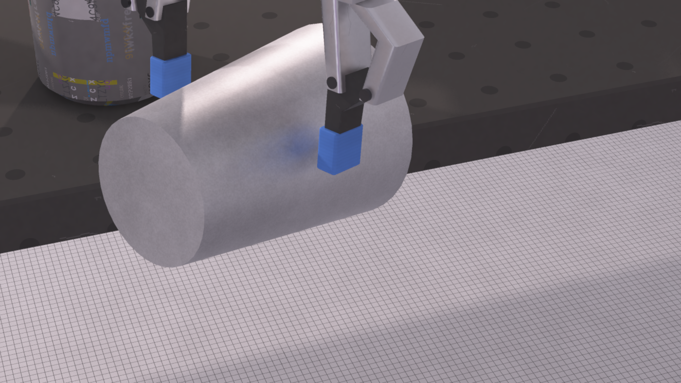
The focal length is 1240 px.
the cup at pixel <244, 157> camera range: 44.7 centimetres
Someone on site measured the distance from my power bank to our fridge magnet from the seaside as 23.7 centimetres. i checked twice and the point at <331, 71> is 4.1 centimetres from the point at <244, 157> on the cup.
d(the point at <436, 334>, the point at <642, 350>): 28.2 centimetres
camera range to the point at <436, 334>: 172.2 centimetres
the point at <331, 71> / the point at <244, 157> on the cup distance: 4.1 centimetres
